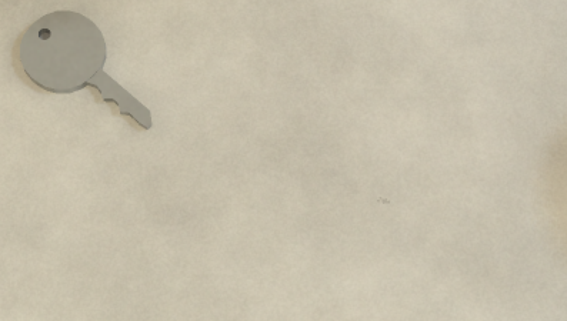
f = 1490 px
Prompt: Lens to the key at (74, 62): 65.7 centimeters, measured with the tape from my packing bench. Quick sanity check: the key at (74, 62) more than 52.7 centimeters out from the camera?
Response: yes

